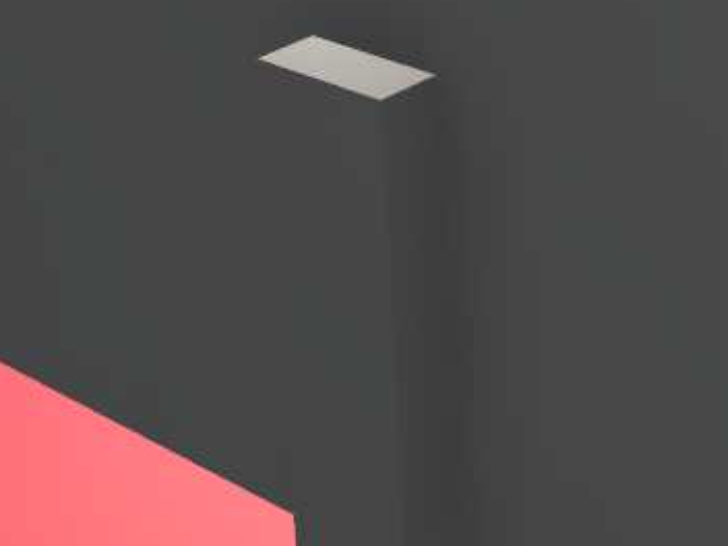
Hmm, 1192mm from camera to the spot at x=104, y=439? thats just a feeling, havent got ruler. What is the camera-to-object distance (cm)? 102.7 centimeters
